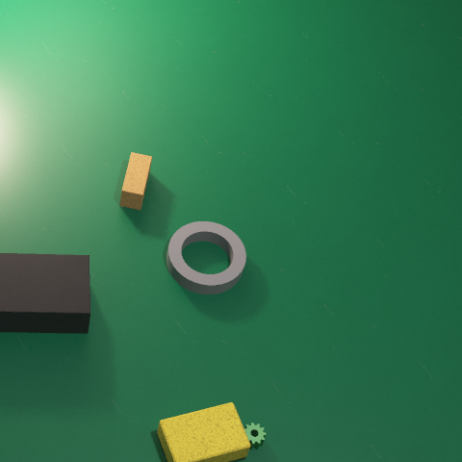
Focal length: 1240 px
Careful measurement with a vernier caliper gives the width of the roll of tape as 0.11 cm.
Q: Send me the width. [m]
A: Roughly 0.11 m. The 0.11 cm figure must have the wrong number or unit.
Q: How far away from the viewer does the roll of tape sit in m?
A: 1.76 m
